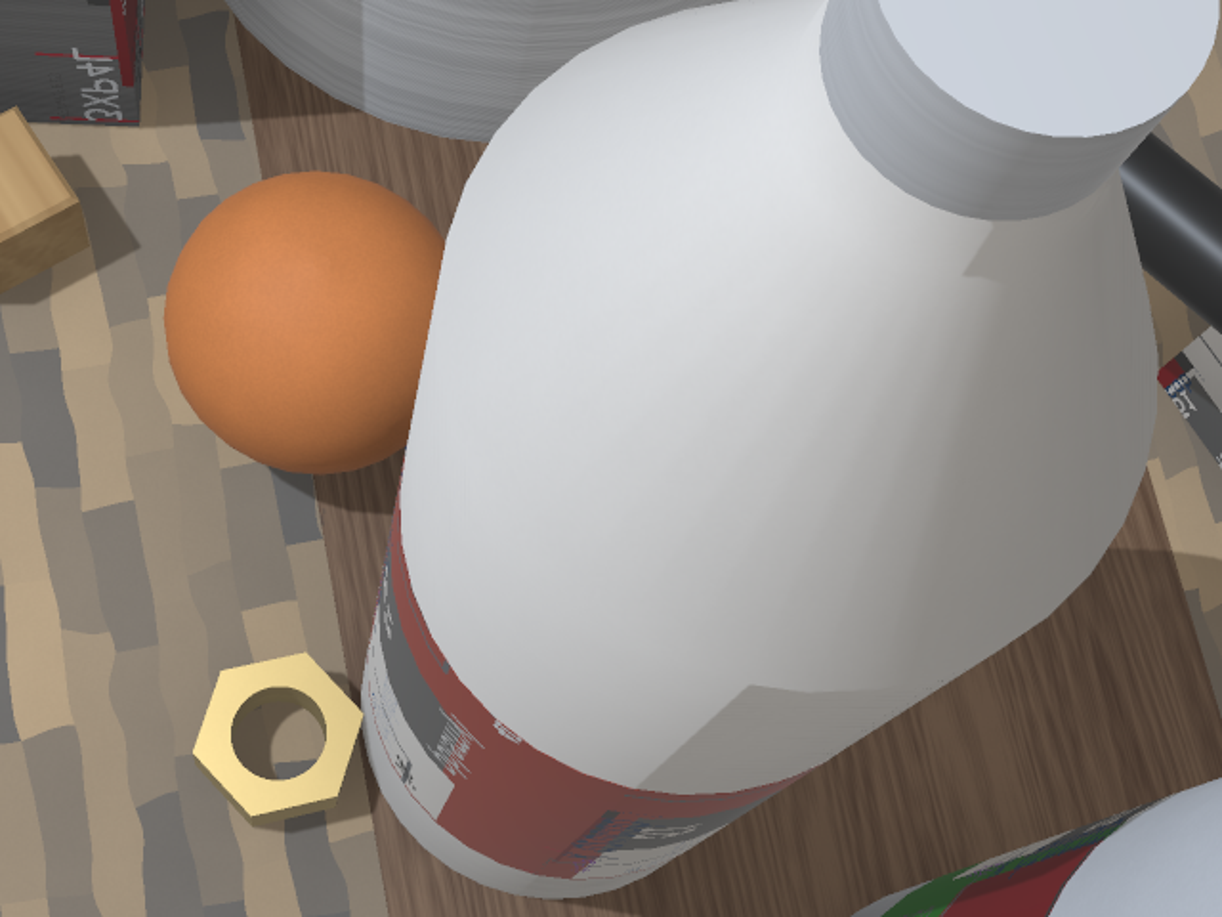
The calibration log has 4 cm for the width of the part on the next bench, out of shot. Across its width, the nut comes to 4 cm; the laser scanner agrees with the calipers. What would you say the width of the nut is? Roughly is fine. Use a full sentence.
Width-wise, the nut comes in at 4 cm.

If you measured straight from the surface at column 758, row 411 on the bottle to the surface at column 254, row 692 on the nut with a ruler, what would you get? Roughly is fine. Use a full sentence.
The direct distance between the surface at column 758, row 411 on the bottle and the surface at column 254, row 692 on the nut works out to 32 cm.

